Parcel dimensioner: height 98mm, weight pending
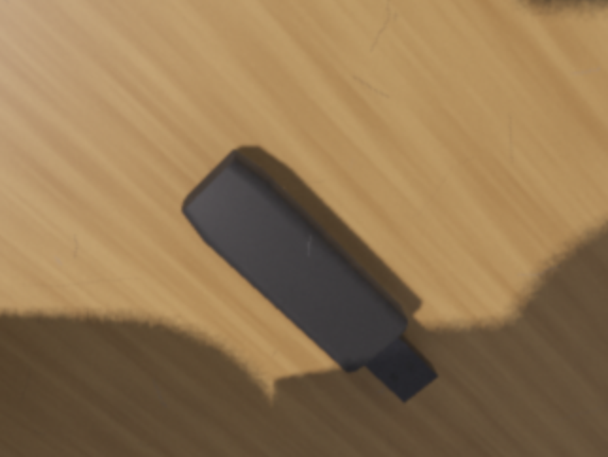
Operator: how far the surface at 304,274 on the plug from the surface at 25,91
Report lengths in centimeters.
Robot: 5.4 centimeters.
